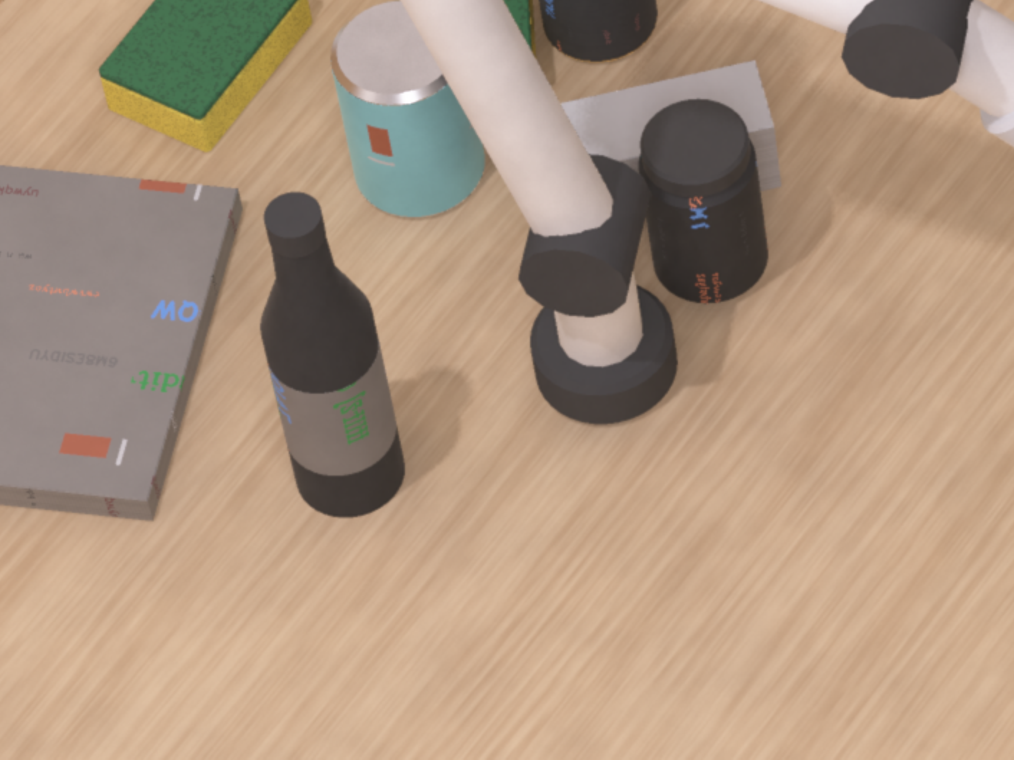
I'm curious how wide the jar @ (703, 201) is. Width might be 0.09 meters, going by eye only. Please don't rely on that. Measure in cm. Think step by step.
Depth ~ 345.1 cm
Endpoints: (649, 208), (760, 193)
Span in pixels = sqrt((760 - 649)**2 + (208 - 193)**2) = 112 px
Focal length ~ 6370 px
Actual span = depth * span in pixels / focal length = 345.1 * 112 / 6370 = 6.1 cm
